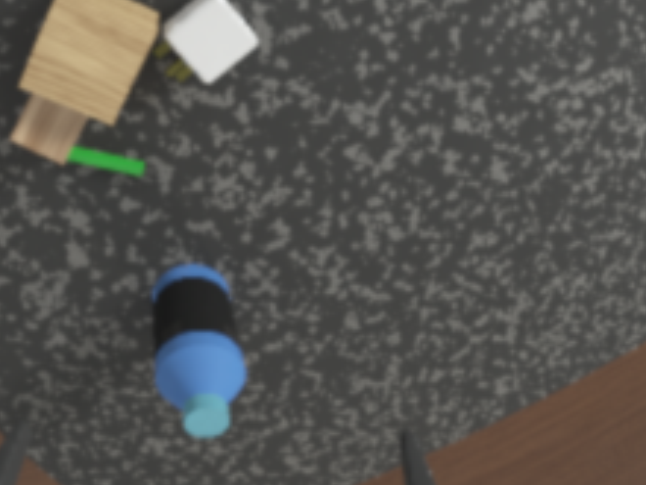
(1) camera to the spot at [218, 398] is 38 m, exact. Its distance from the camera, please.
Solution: About 37.8 cm, going by the photo. Is 38 m a typo?
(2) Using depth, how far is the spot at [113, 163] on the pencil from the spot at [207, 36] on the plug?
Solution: about 11.5 cm
